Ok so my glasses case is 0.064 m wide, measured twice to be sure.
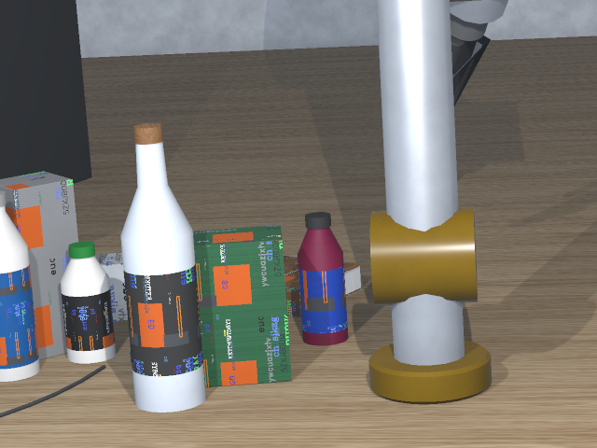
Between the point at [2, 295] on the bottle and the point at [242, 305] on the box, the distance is 0.3 m.
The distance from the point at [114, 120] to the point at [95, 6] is 1 m.
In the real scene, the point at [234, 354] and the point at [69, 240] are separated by 0.3 m, point to point.
